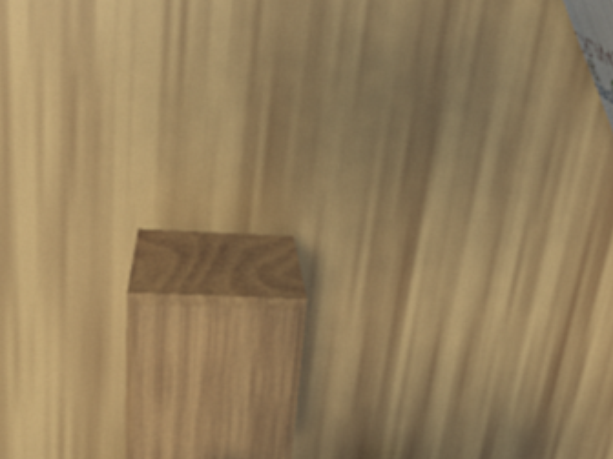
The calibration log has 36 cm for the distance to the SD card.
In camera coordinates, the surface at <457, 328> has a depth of 20 cm.
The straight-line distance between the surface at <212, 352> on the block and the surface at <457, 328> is 6 cm.
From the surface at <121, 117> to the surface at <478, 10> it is 7 cm.
